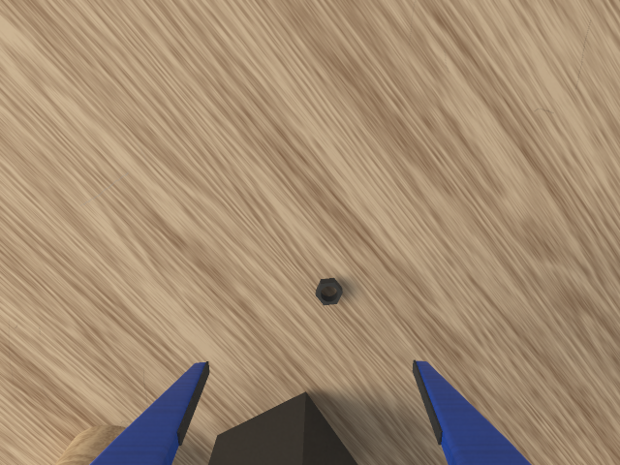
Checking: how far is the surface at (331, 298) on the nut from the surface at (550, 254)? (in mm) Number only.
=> 90
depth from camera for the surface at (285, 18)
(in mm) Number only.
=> 142
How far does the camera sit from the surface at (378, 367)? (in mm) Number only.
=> 182
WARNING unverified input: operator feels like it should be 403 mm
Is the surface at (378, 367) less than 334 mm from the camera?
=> yes
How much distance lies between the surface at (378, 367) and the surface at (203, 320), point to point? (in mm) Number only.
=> 79
